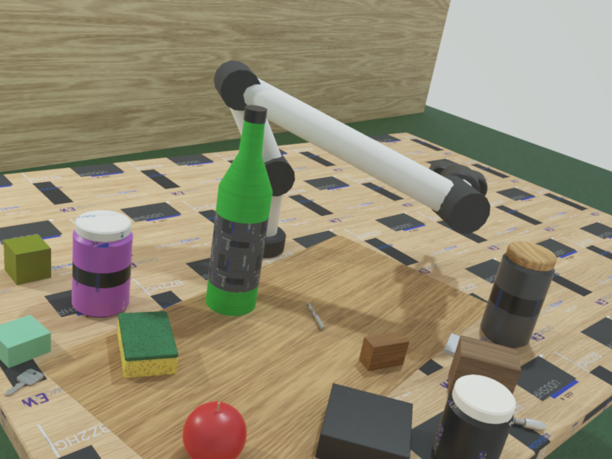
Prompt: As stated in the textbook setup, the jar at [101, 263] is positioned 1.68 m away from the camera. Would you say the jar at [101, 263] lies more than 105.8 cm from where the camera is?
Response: yes

